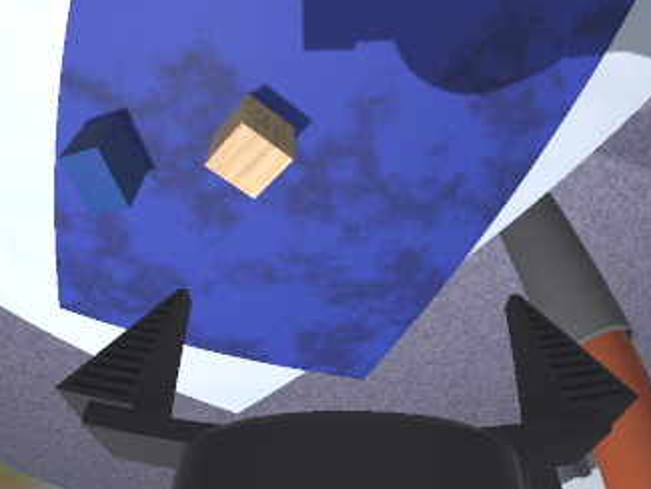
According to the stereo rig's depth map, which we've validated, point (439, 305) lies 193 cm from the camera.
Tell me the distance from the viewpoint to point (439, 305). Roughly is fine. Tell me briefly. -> I'll go with the given 193 cm.
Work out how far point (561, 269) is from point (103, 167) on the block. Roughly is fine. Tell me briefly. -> Straight line: 58 cm.
